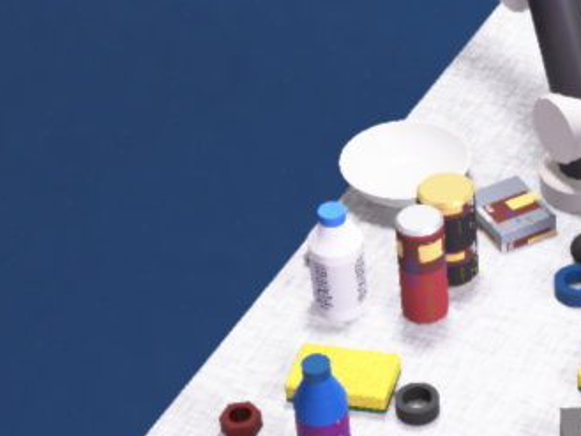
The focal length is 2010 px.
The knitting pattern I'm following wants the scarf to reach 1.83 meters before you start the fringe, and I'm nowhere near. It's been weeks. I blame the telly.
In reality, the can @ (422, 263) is 0.05 meters wide.
